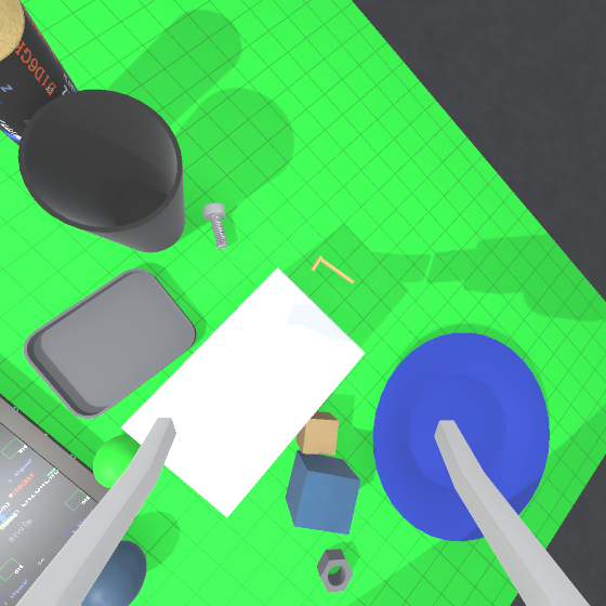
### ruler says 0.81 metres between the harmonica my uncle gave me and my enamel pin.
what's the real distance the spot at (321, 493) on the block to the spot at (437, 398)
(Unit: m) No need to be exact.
0.15 metres.

